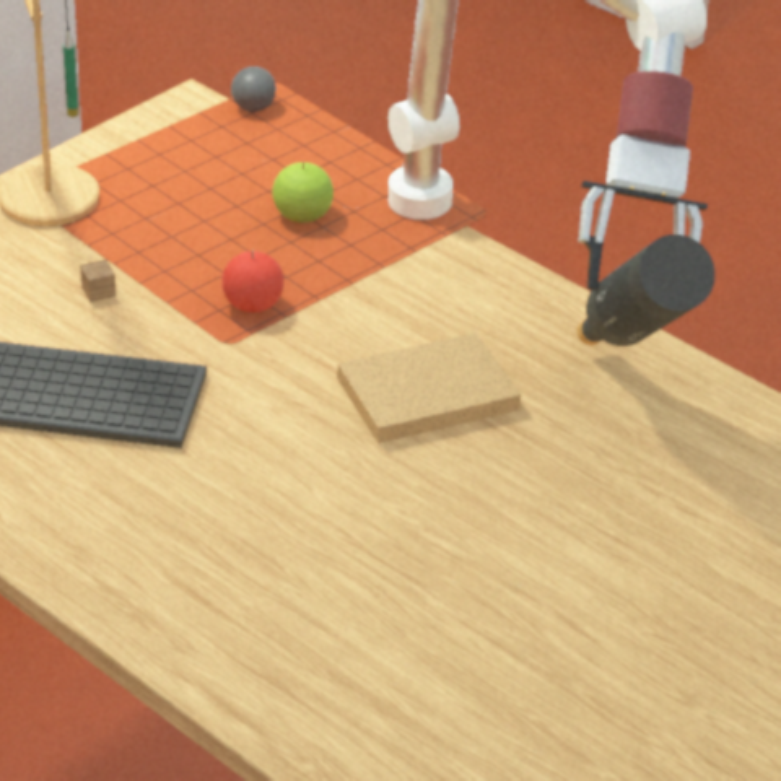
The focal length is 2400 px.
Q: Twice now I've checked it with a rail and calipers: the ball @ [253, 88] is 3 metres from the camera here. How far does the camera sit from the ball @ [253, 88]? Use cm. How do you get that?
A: Distance from the camera ≈ 300.0 cm (given)
There's nothing to calculate: the depth is 300.0 cm.
